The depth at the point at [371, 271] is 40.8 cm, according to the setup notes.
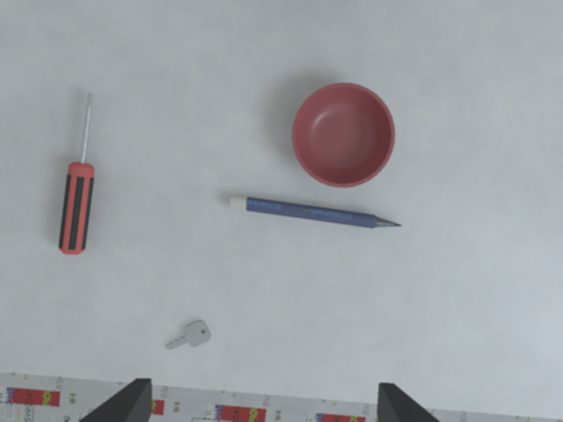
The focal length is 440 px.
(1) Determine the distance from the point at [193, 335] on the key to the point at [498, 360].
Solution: Taking depth into account, the point at [193, 335] on the key and the point at [498, 360] are 29 cm apart.
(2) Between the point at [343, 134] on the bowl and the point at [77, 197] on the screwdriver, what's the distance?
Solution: The point at [343, 134] on the bowl and the point at [77, 197] on the screwdriver are 23.2 cm apart.
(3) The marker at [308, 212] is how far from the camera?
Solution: The z-distance from the camera to the marker at [308, 212] is 38.7 cm.
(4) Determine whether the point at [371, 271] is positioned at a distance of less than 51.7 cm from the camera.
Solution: Yes.
